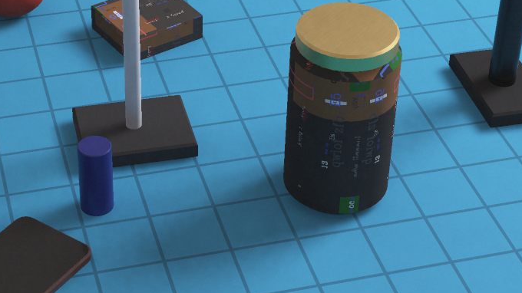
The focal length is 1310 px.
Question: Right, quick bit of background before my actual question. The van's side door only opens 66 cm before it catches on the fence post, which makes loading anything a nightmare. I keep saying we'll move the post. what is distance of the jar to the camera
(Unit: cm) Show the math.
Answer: True size ≈ 16.3 cm
Edges: (328, 212), (351, 2)
Size in pixels = √((351 − 328)² + (212 − 2)²) = 211 px
Depth = focal length × true size ÷ size in pixels = 1310 × 16.3 ÷ 211 = 101.2 cm
